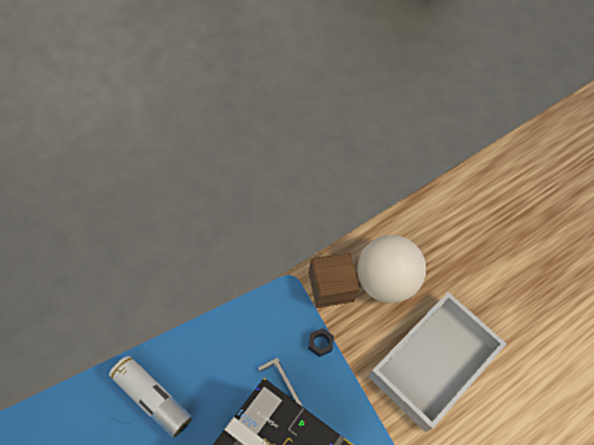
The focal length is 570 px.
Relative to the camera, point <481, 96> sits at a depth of 183 cm.
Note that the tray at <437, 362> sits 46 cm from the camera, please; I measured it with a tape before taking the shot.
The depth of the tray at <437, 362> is 46 cm.
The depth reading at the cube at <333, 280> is 46 cm.
